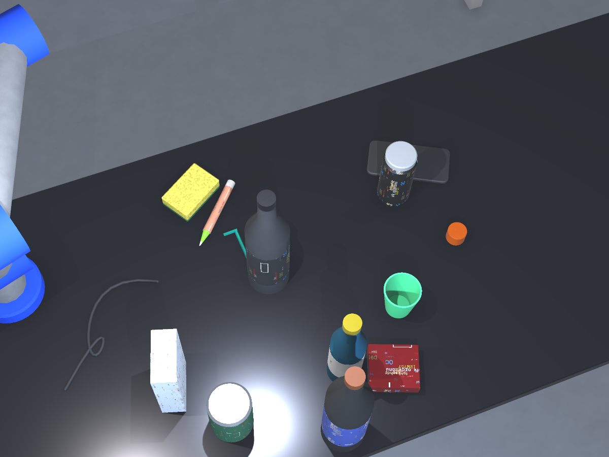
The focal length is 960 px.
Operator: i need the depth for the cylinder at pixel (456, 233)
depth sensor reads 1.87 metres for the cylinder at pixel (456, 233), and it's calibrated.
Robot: 1.87 metres
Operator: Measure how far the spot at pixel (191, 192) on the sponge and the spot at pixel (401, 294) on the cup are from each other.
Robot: 0.46 metres
